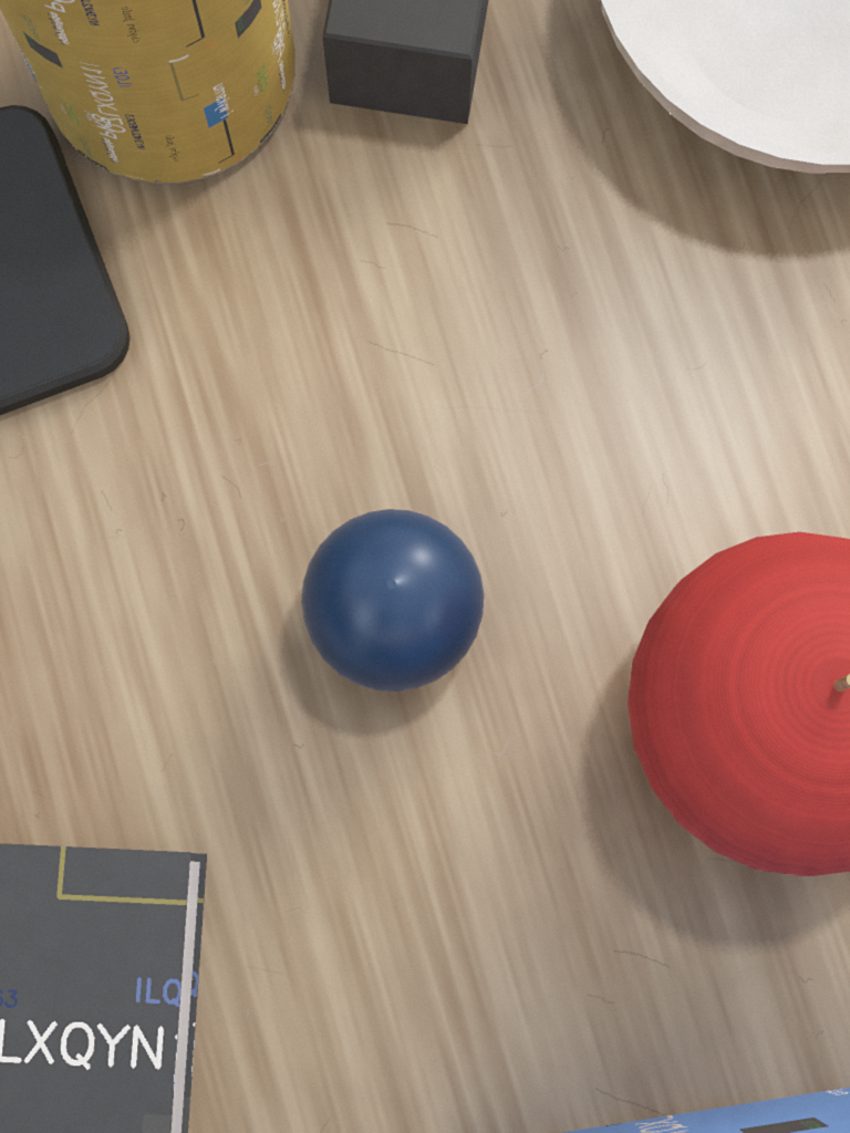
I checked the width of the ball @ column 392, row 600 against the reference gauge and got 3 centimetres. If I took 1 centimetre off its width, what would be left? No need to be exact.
2 centimetres

